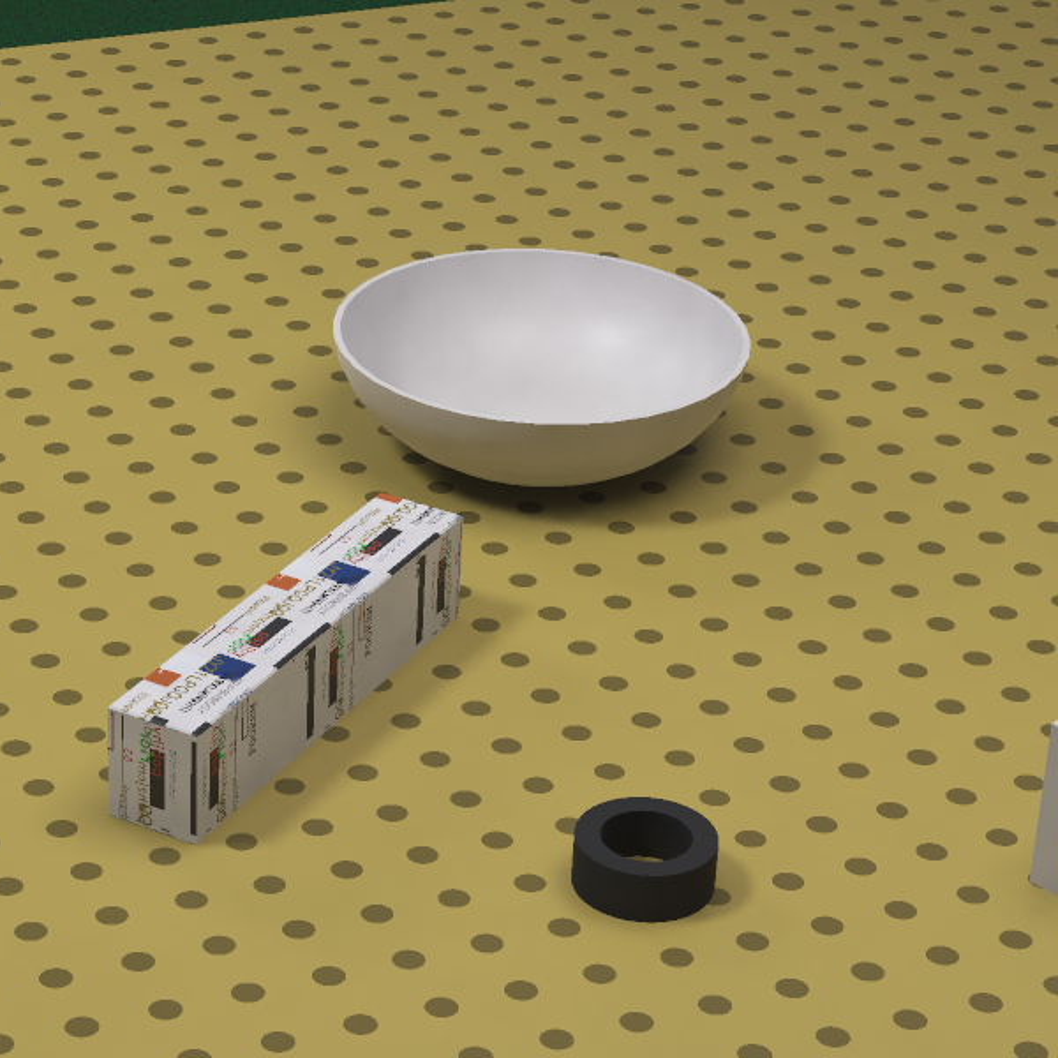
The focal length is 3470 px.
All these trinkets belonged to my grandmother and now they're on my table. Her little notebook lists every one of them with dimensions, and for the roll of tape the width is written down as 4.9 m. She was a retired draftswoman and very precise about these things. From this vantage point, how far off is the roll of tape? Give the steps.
4.9 m can't be right, so I'll go by the picture.
True size: about 4.9 cm
Opposite edges: (574, 854), (716, 864)
Apparent size = sqrt((716 - 574)^2 + (864 - 854)^2) = 142 px
Distance = focal length * true size / apparent size = 3470 * 4.9 / 142 = 119.7 cm
